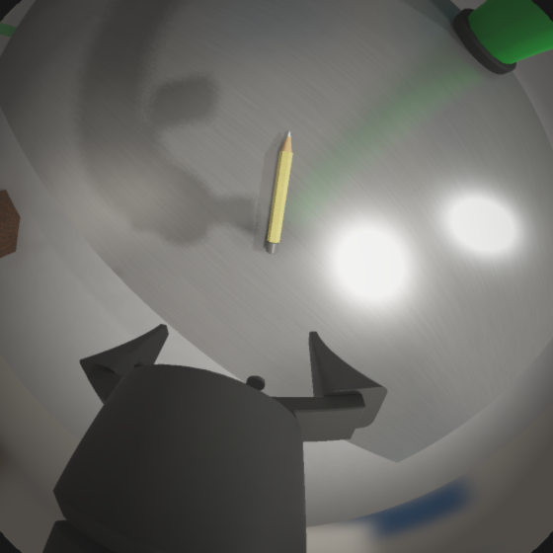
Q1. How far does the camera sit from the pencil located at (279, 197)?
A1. 17.7 cm

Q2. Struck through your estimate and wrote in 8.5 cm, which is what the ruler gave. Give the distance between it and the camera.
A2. 8.5 cm

